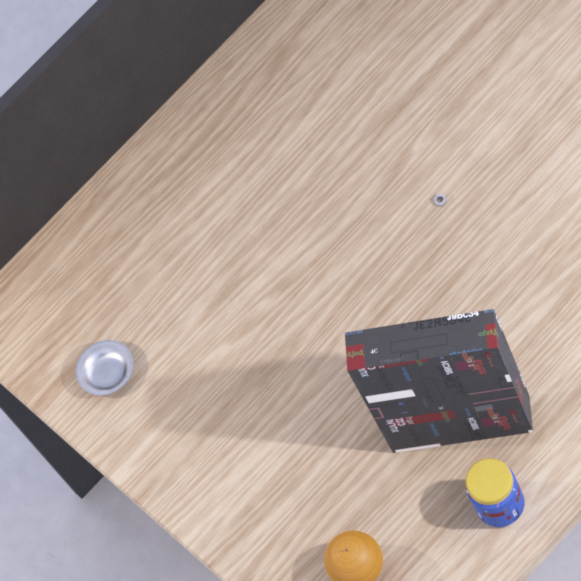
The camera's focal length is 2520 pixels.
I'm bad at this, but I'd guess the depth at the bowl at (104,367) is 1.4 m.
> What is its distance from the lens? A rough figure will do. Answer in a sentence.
Its depth is about 3.6 m.
